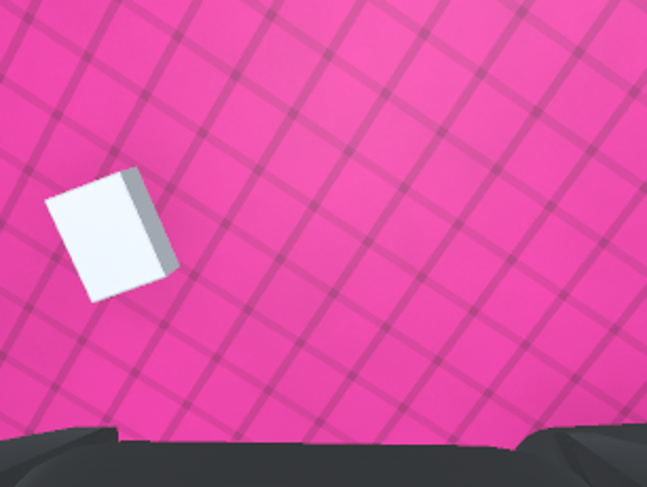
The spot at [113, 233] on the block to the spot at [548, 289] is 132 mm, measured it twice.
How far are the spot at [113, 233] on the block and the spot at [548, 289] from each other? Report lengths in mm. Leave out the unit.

132

